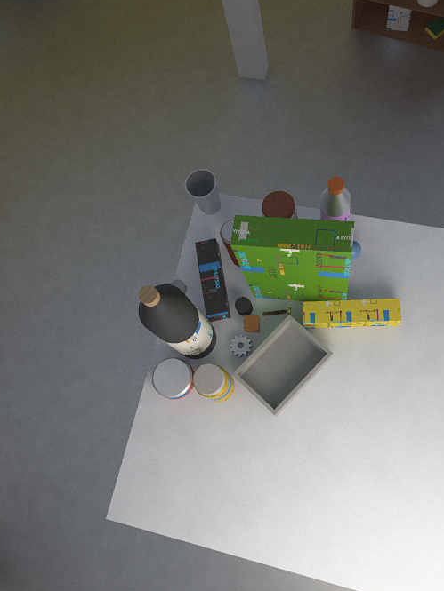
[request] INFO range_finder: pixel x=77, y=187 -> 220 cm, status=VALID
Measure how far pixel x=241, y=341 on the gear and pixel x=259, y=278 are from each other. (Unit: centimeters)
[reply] 14.3 cm
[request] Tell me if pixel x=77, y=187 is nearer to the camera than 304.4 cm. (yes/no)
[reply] yes
